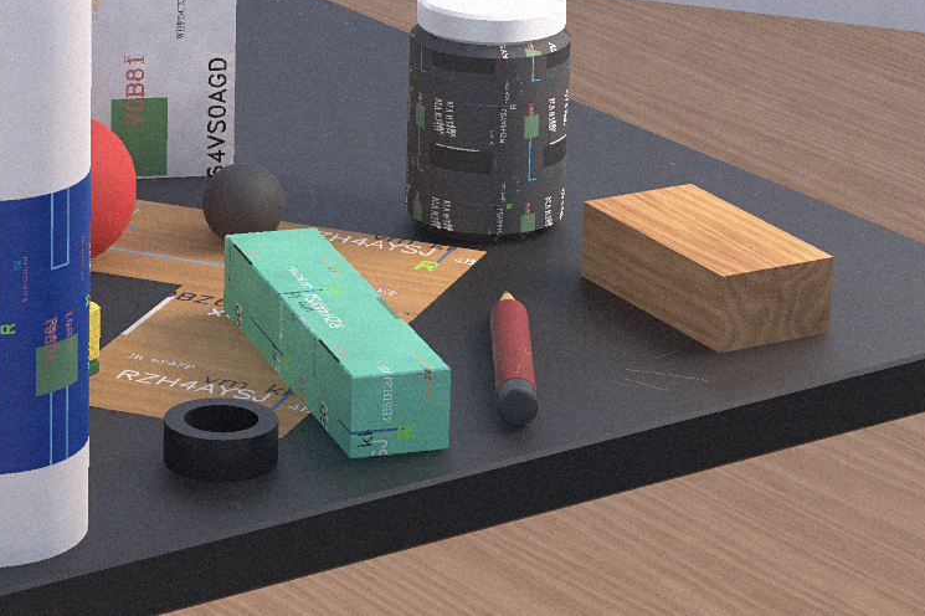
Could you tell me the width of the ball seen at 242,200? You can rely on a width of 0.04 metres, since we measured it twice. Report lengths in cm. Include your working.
Actual size ≈ 4.0 cm (your figure)
No estimate is needed, so the answer is 4.0 cm.
